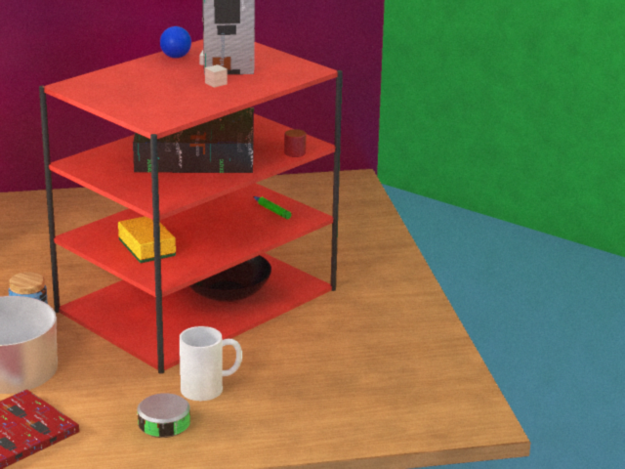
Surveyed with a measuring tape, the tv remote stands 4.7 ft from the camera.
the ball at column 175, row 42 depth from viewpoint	8.6 ft.
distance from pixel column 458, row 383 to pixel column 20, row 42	3.9 ft.
